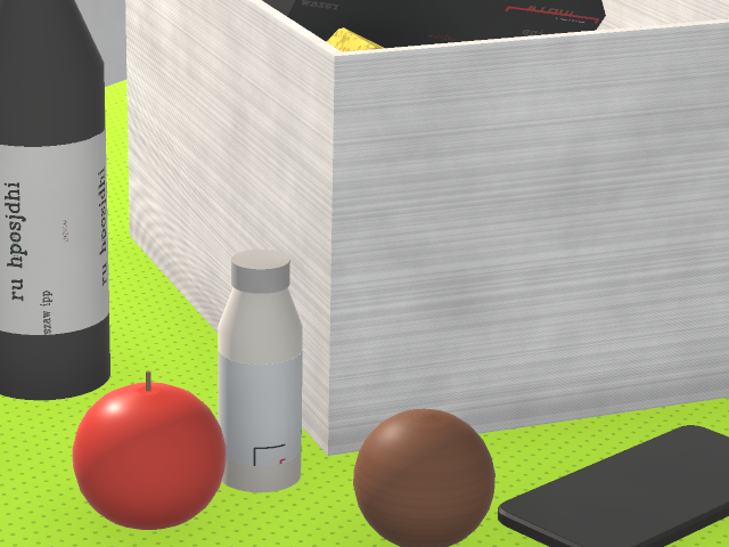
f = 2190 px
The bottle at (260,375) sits 111 centimeters from the camera.
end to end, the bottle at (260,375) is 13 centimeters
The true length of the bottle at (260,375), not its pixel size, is 13 centimeters.
